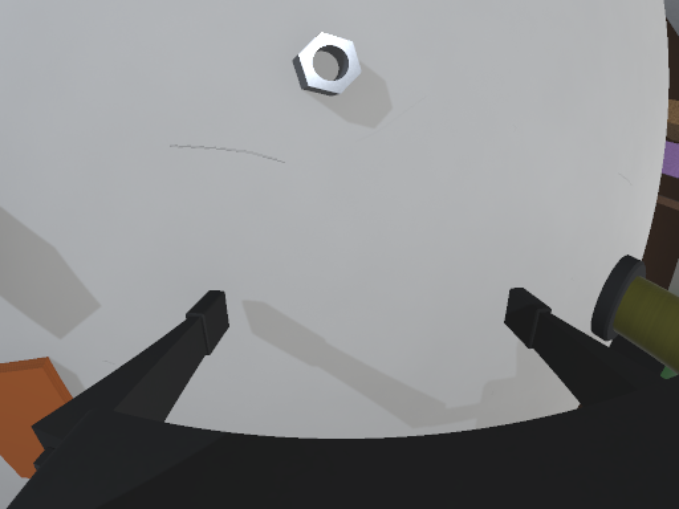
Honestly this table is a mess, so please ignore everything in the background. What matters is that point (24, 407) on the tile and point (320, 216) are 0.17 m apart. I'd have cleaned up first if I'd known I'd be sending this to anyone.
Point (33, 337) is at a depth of 0.098 m.
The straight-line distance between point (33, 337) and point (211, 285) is 0.089 m.
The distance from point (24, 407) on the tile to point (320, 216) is 0.17 m.
